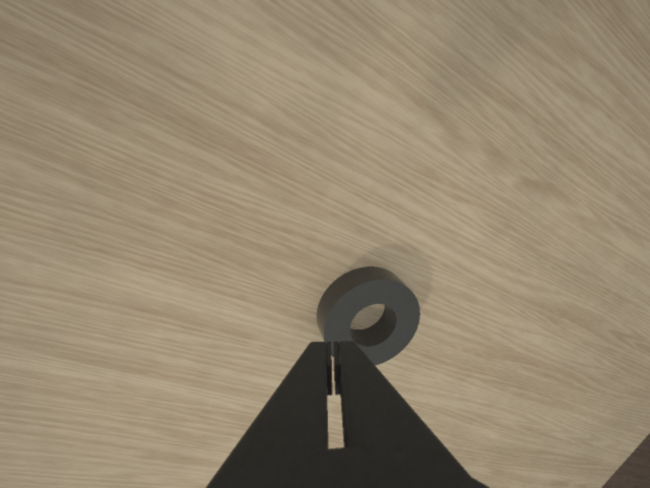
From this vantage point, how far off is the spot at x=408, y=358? about 275 mm
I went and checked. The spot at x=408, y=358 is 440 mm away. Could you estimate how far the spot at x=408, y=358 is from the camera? 440 mm
